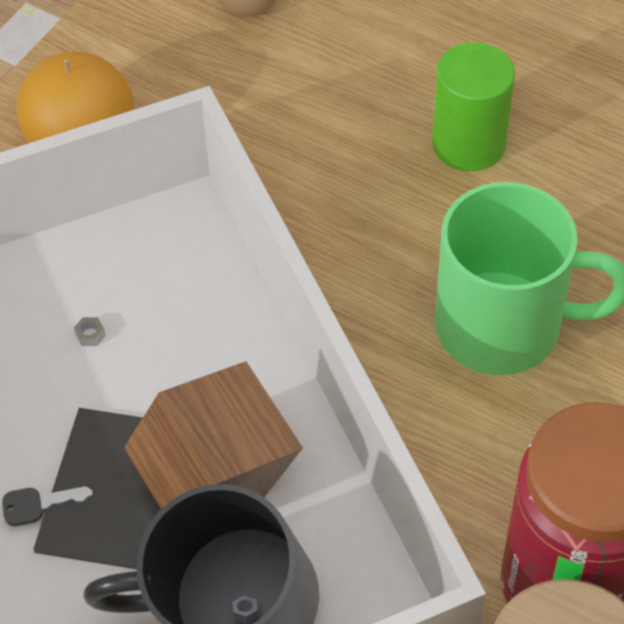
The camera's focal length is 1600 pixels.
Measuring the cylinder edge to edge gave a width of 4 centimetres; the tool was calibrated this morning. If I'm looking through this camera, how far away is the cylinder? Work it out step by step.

Physical size = 4.0 cm (as stated)
Edge pixels: (435, 102), (509, 111)
Apparent size = √((509 − 435)² + (111 − 102)²) = 75 px
Distance = focal length × physical size / apparent size = 1600 × 4.0 / 75 = 85.3 cm
